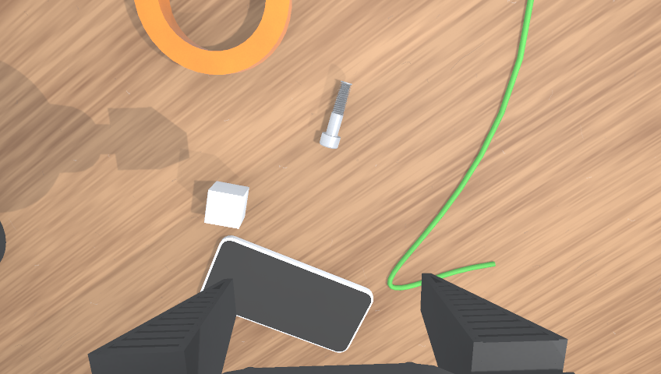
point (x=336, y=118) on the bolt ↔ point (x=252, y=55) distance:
3.1 in
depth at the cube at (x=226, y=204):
13 in
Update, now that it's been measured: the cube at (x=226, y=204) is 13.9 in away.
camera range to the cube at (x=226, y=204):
13.9 in
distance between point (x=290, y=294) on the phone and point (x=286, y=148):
5.6 in
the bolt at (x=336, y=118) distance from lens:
13.8 in
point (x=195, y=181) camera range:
14.9 in
